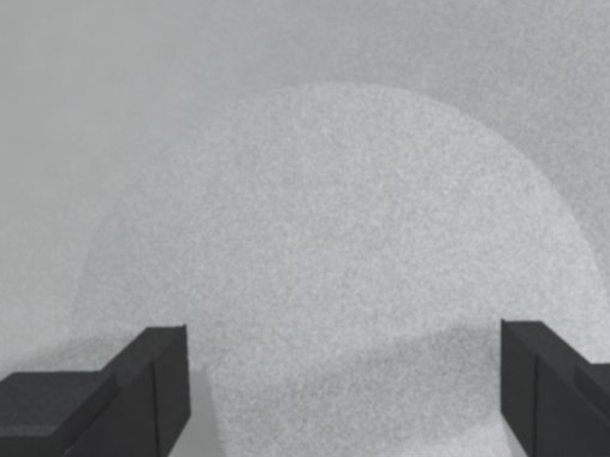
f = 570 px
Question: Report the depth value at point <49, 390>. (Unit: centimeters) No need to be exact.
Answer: 10

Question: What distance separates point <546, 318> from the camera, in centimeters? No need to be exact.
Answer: 14

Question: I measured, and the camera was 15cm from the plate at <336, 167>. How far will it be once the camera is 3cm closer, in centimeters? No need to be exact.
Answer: 12

